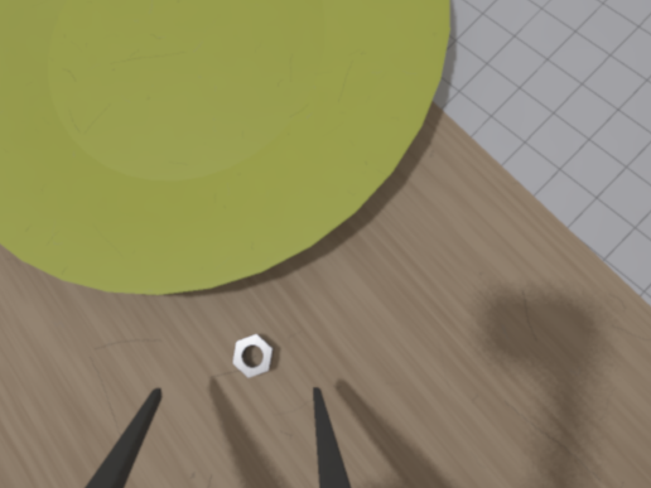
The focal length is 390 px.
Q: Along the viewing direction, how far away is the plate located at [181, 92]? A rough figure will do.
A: 8 inches
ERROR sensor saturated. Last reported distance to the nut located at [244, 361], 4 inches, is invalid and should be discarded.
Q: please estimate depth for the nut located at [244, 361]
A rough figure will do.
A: 7 inches
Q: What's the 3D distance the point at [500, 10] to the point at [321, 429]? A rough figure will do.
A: 8 inches
